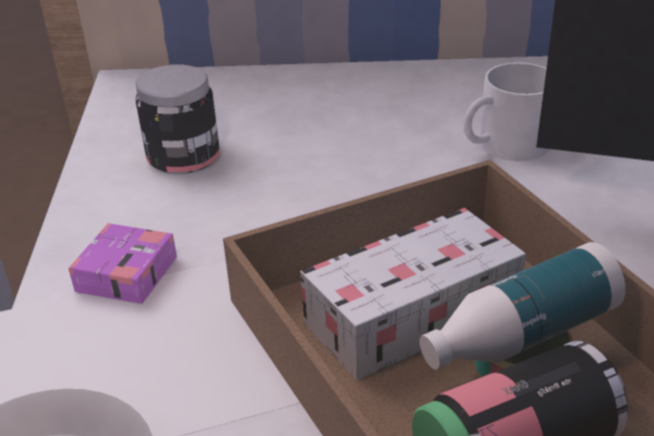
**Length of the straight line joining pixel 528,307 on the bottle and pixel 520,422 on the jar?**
0.116 m.

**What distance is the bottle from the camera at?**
0.74 m.

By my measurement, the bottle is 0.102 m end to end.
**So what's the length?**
0.102 m.

